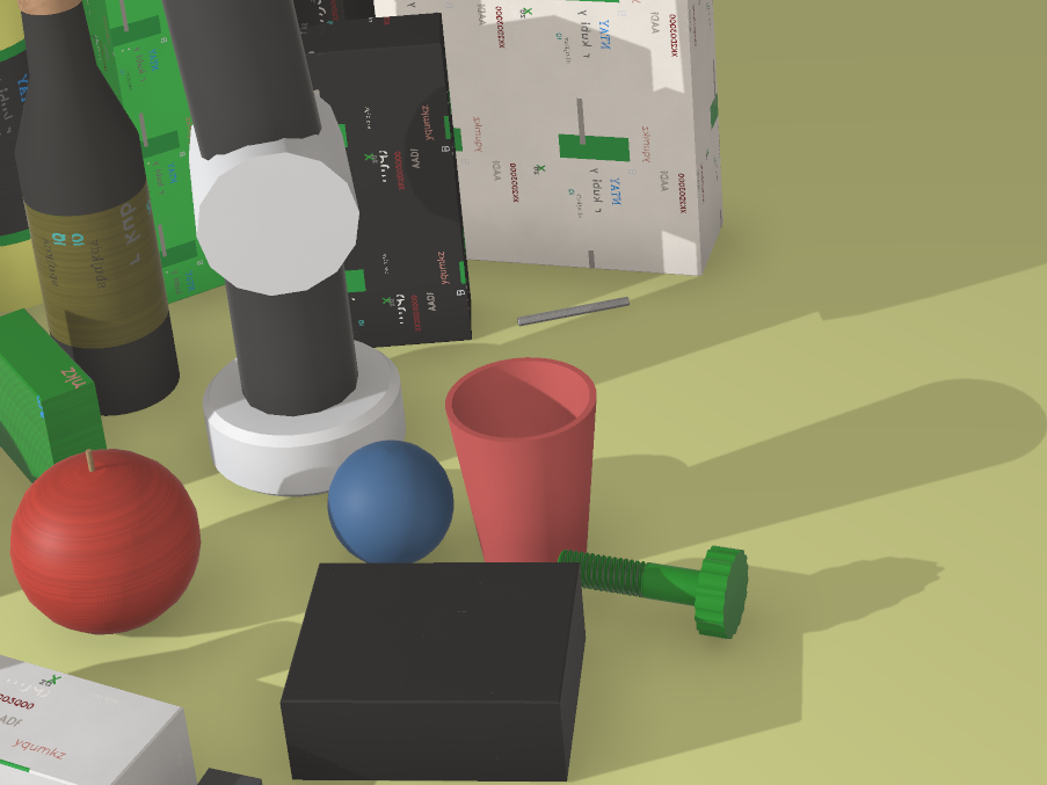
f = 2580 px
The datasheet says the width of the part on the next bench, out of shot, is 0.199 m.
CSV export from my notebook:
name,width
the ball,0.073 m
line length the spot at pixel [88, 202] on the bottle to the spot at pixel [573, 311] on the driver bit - 0.348 m
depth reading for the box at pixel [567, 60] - 1.757 m
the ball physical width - 0.073 m
